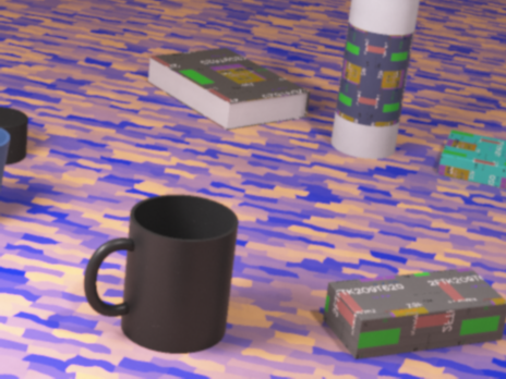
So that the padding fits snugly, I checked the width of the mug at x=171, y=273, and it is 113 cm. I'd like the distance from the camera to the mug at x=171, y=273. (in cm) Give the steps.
113 cm can't be right, so I'll go by the picture.
Actual size: about 11.3 cm
Edge pixels: (87, 263), (231, 280)
Apparent size = sqrt((231 - 87)^2 + (280 - 263)^2) = 145 px
Focal length: about 1200 px
Depth = focal length * actual size / apparent size = 1200 * 11.3 / 145 = 93.5 cm
